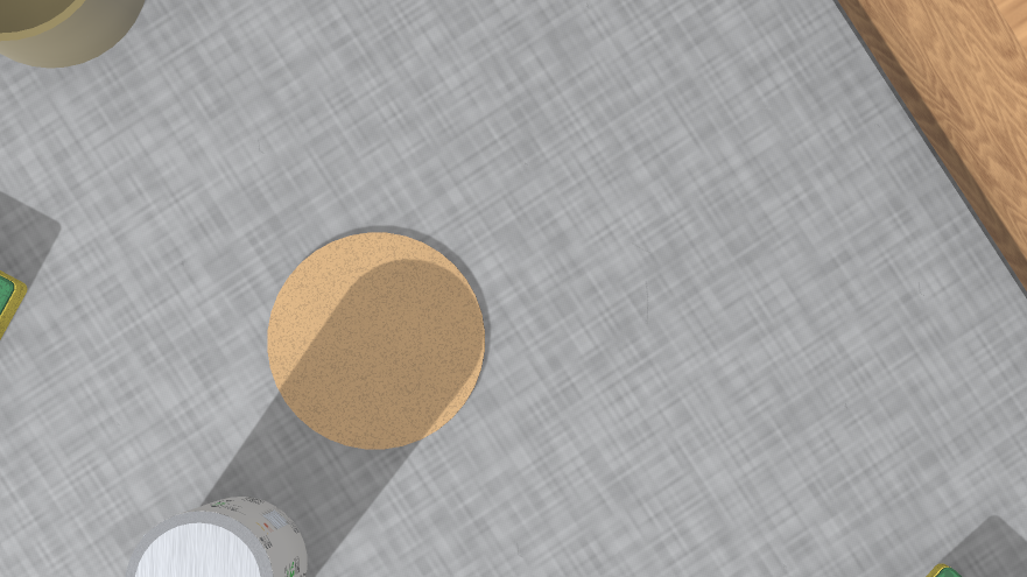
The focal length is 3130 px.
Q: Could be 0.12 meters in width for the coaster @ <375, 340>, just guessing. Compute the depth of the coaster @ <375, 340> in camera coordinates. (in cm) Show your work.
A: Actual size ≈ 8.7 cm
Edge pixels: (267, 340), (484, 340)
Size in pixels = 484 − 267 = 217 px
Distance = focal length × actual size ÷ size in pixels = 3130 × 8.7 ÷ 217 = 125.5 cm
